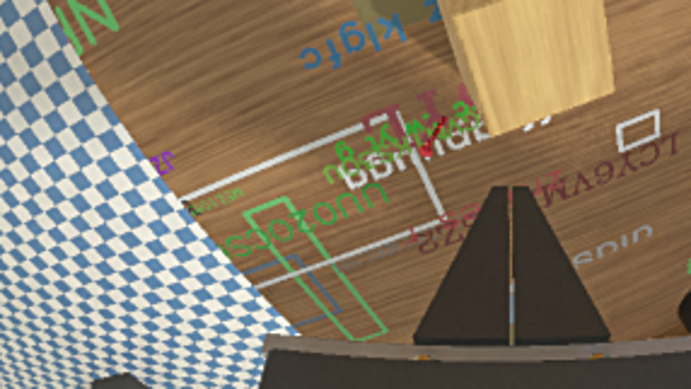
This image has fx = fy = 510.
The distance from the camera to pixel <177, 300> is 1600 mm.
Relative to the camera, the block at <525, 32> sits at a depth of 168 mm.
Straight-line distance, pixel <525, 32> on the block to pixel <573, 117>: 112 mm.
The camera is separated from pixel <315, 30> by 226 mm.
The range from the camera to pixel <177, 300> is 1600 mm.
